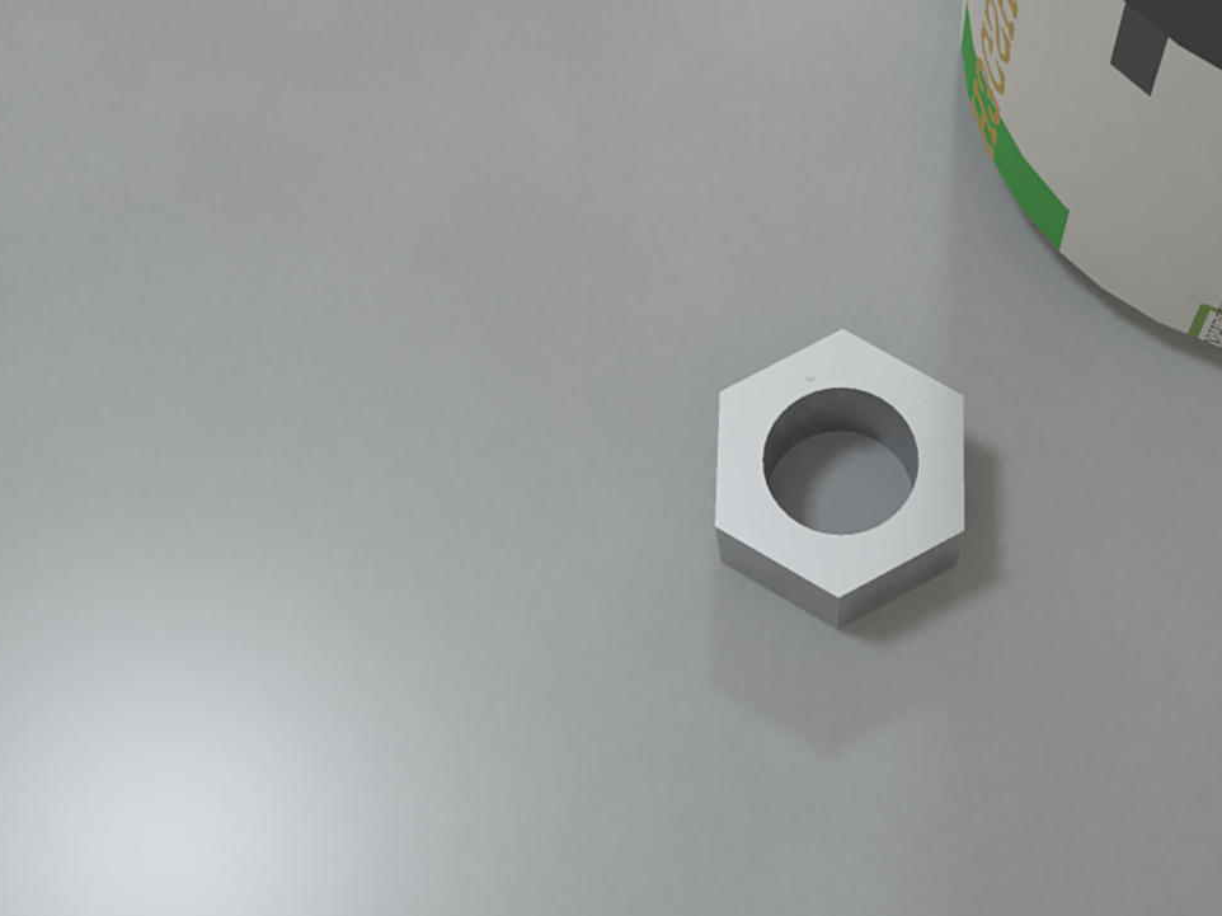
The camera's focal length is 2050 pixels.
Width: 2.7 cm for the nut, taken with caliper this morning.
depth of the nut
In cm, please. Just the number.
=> 23.3
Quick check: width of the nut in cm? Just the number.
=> 2.7
